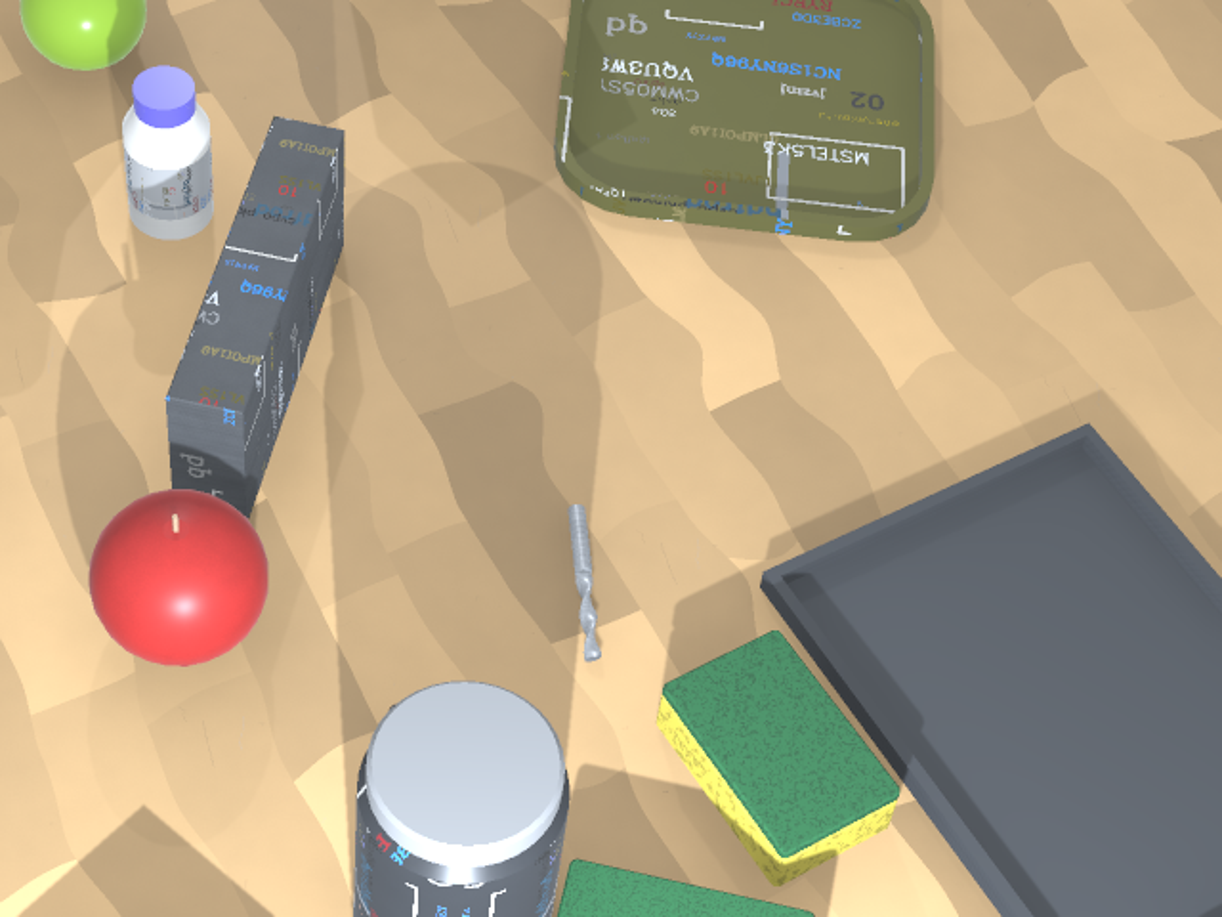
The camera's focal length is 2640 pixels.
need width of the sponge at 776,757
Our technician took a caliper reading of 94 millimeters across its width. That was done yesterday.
94 millimeters
